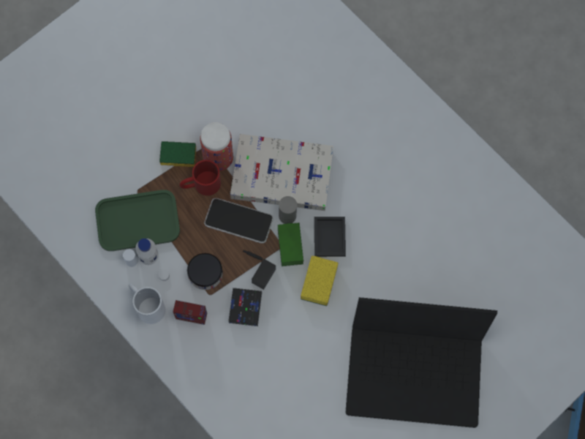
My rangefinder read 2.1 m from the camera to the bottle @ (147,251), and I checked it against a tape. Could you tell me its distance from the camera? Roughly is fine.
2.1 m
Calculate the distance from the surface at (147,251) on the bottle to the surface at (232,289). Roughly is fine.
0.2 m
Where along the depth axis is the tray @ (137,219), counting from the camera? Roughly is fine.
2.2 m
